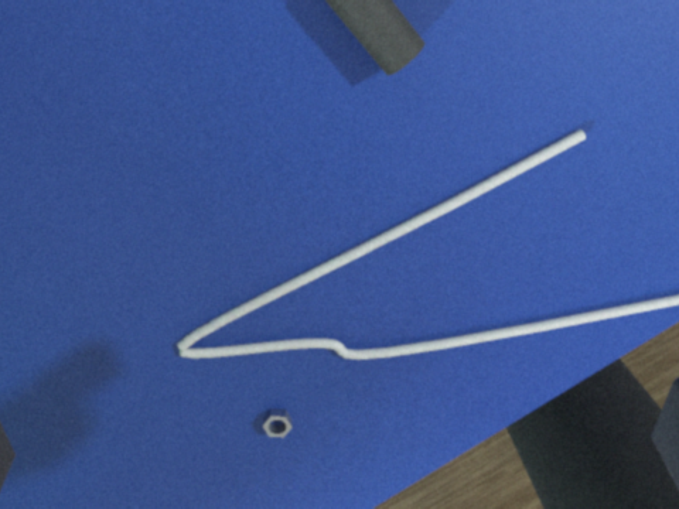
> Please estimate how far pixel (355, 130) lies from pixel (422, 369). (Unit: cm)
About 9.5 centimeters
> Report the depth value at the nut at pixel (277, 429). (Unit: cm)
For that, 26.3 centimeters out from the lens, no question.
26.3 centimeters
